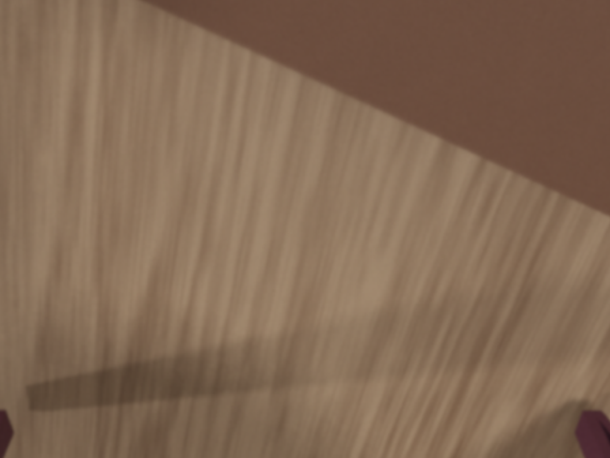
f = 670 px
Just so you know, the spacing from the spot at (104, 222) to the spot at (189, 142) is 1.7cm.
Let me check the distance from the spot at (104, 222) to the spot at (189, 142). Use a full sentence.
In the real scene, the spot at (104, 222) and the spot at (189, 142) are separated by 1.7cm, point to point.
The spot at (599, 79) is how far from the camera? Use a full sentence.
In camera coordinates, the spot at (599, 79) has a depth of 7.5cm.
